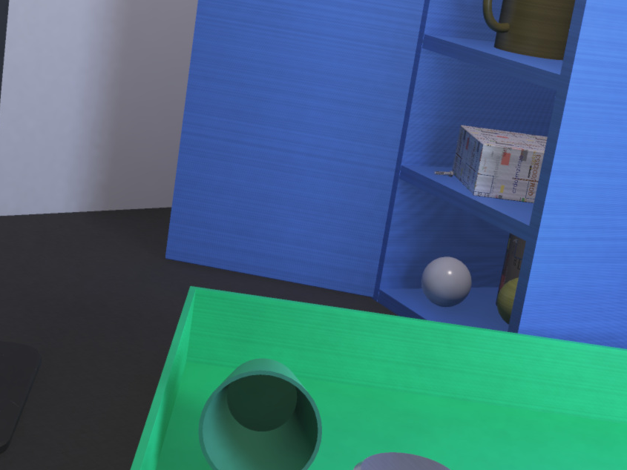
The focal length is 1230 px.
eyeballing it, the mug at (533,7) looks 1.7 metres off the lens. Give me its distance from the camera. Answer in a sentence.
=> I'd say 1.278 metres.
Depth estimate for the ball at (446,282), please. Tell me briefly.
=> 1.364 metres or so.
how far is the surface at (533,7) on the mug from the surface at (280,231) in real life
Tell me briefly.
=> About 0.386 metres, straight-line.
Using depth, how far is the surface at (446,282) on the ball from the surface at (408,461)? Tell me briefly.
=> Around 0.648 metres.
